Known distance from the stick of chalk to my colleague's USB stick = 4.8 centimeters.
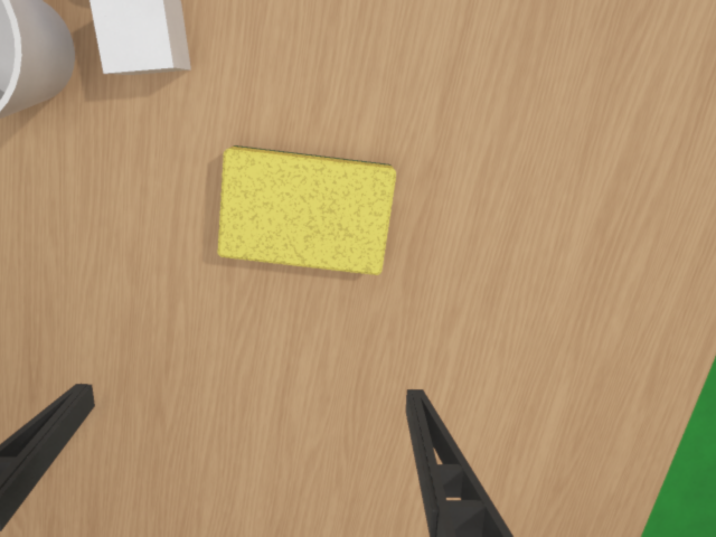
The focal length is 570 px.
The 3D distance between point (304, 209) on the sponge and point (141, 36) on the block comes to 13.3 centimeters.
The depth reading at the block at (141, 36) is 30.9 centimeters.
